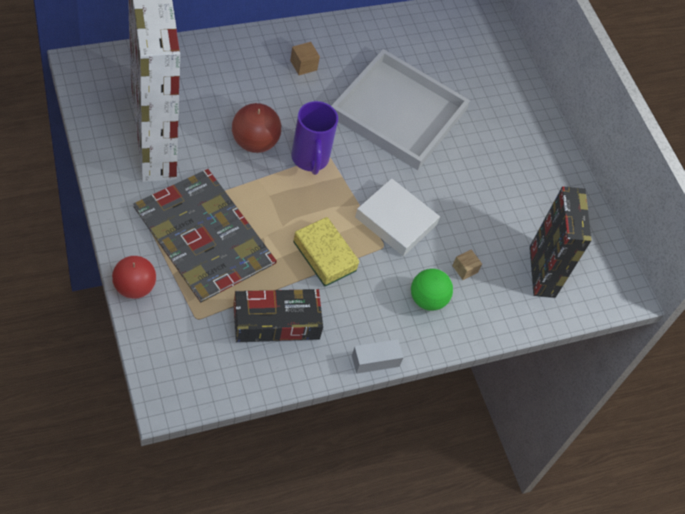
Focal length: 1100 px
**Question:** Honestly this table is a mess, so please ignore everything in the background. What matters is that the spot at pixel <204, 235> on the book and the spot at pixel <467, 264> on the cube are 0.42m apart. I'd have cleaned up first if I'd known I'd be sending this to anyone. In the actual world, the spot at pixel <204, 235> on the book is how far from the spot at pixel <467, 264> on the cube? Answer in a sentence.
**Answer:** Measured in 3D, the distance from the spot at pixel <204, 235> on the book to the spot at pixel <467, 264> on the cube is 0.42m.

